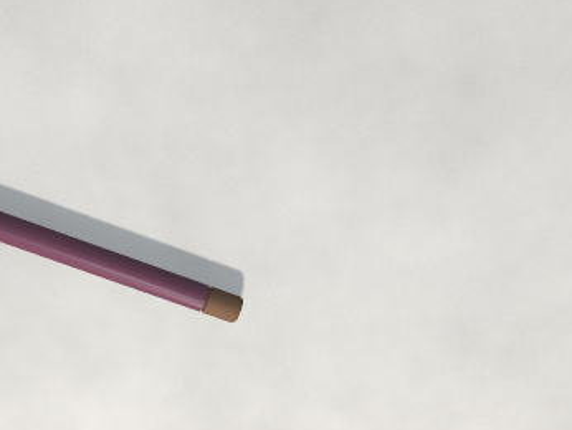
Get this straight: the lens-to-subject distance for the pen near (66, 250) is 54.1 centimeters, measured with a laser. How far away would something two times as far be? 108.2 centimeters
